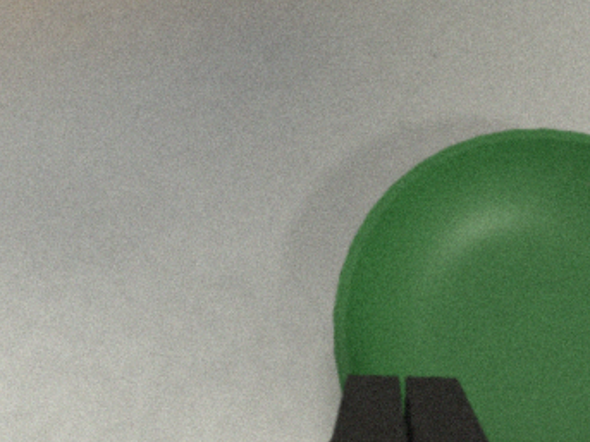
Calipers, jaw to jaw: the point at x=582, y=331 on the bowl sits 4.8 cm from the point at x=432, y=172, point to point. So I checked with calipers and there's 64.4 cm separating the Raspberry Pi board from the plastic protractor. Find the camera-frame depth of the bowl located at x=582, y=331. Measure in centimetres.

16.3 cm.

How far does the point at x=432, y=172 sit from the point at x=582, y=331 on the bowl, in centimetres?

4.8 cm.

